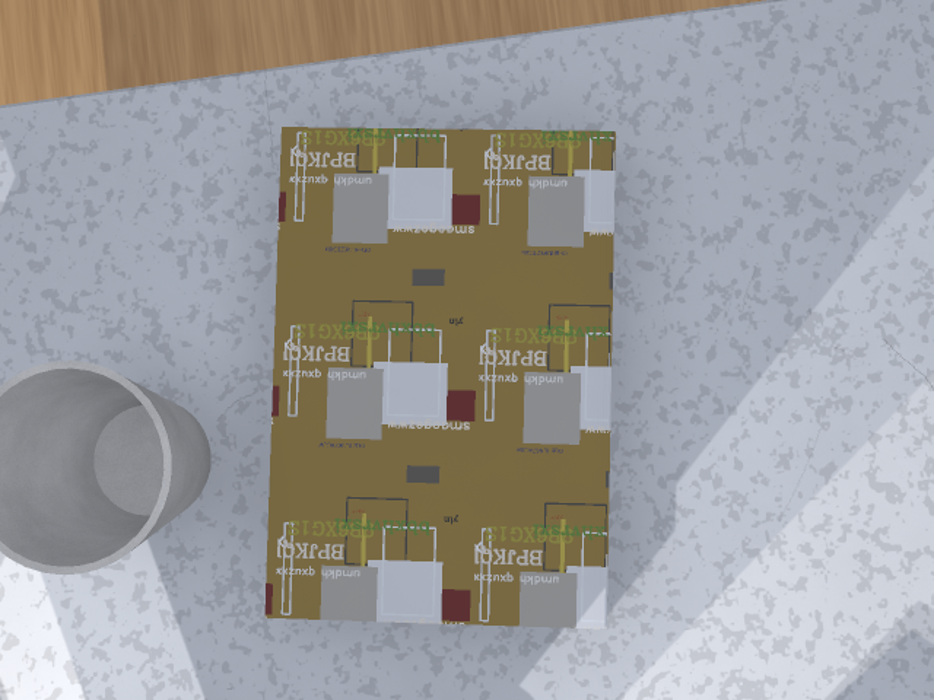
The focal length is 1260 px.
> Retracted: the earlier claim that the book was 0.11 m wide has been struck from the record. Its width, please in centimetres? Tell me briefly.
The physical width of the book comes out to 14.7 cm.
